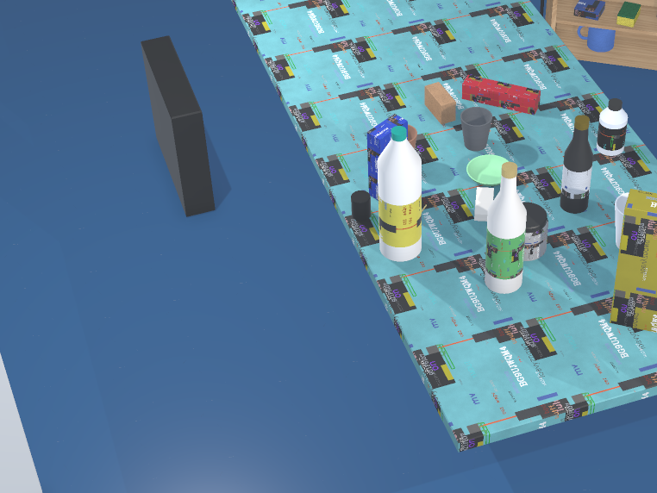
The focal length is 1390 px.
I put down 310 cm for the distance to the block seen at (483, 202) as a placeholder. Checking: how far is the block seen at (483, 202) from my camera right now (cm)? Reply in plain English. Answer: Measured from the camera, the block seen at (483, 202) is 299 cm away.
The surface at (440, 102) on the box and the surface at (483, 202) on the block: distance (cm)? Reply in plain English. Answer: The distance from the surface at (440, 102) on the box to the surface at (483, 202) on the block is 32 cm.
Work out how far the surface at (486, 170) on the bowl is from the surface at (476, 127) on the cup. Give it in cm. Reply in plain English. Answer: The 3D distance between the surface at (486, 170) on the bowl and the surface at (476, 127) on the cup comes to 10 cm.
